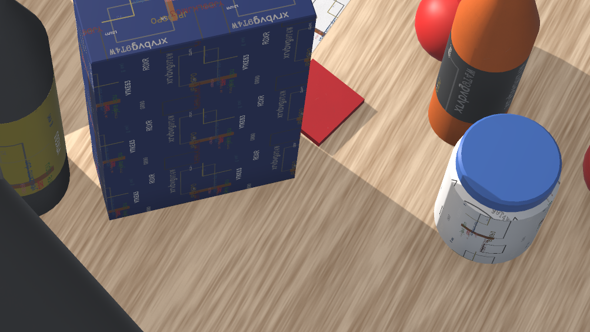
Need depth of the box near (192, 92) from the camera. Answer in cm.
Somewhere near 99.7 centimeters.
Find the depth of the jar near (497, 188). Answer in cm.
Around 104.2 centimeters.
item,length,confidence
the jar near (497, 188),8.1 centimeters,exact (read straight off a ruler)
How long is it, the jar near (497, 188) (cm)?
8.1 centimeters end to end.
